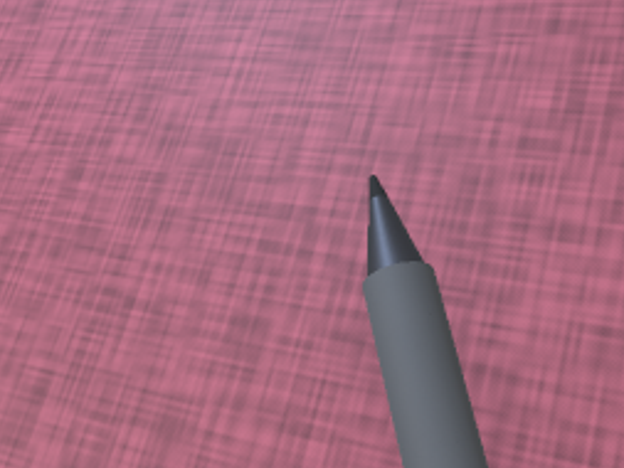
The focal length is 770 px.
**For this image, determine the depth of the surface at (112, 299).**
Depth: 20.6 centimeters.

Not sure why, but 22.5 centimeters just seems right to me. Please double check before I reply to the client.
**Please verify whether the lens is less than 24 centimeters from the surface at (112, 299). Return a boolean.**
True

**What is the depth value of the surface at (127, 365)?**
The camera is 19.6 centimeters from the surface at (127, 365).

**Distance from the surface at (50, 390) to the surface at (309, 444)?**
Somewhere around 7.4 centimeters.

